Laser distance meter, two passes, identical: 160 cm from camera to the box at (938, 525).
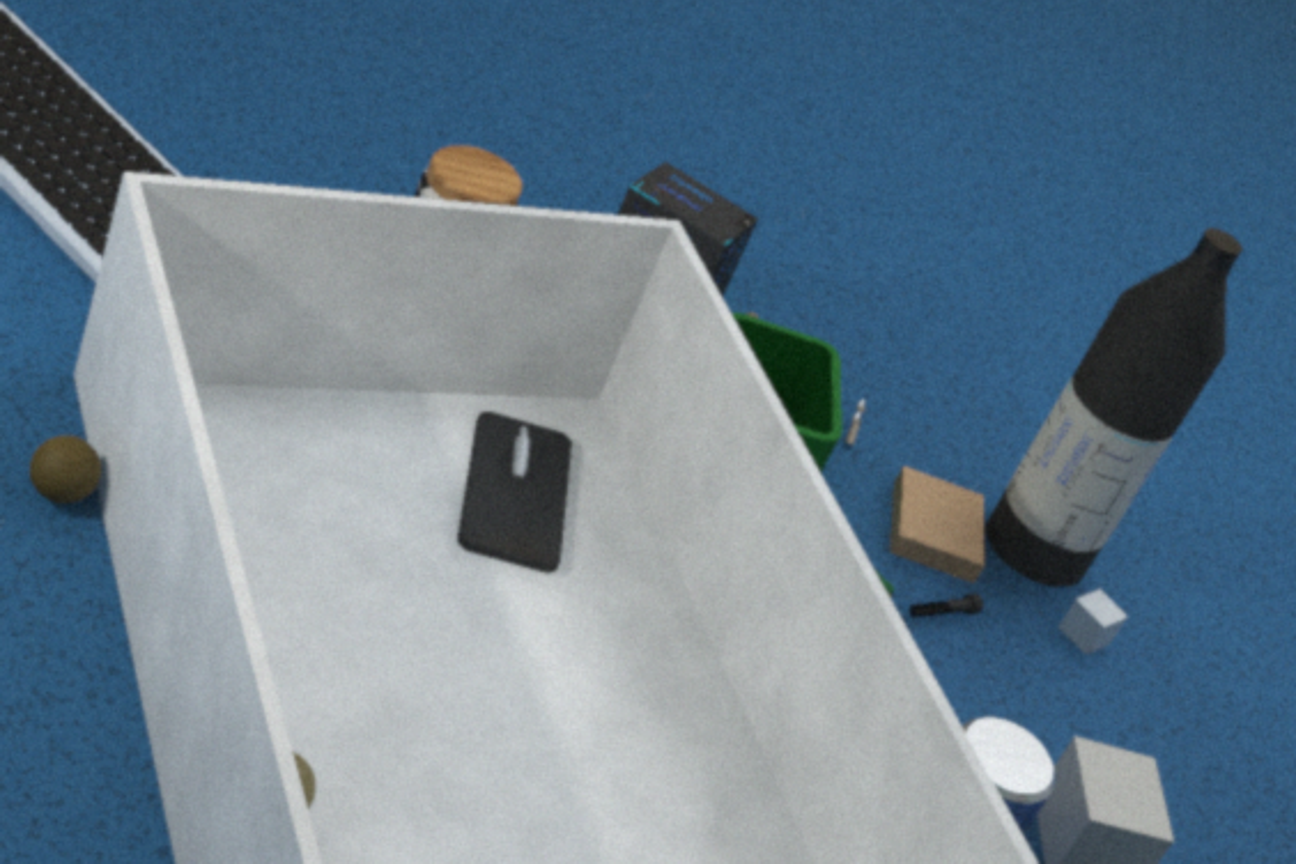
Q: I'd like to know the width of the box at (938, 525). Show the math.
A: Depth ≈ 160.0 cm (your figure)
Endpoints: (892, 507), (983, 541)
Apparent size = √((983 − 892)² + (541 − 507)²) = 97 px
Focal length ≈ 2050 px
Real size = depth × apparent size / focal length = 160.0 × 97 / 2050 = 7.6 cm
